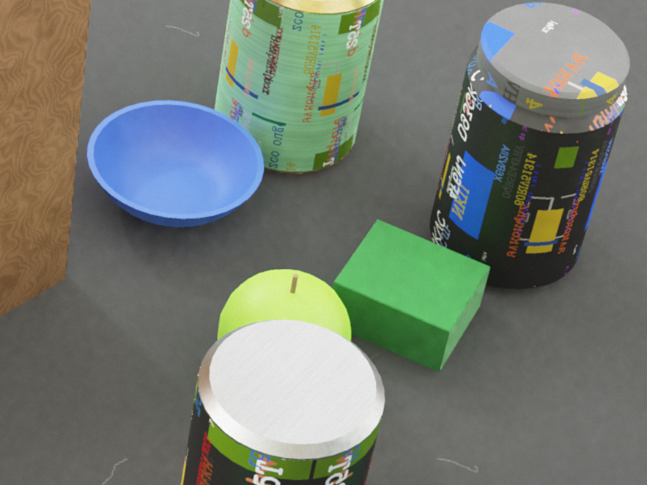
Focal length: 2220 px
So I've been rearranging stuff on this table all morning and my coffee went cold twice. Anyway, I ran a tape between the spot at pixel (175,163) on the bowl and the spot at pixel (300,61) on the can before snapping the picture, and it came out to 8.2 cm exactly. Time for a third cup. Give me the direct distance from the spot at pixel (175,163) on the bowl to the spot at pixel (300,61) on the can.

8.2 cm.

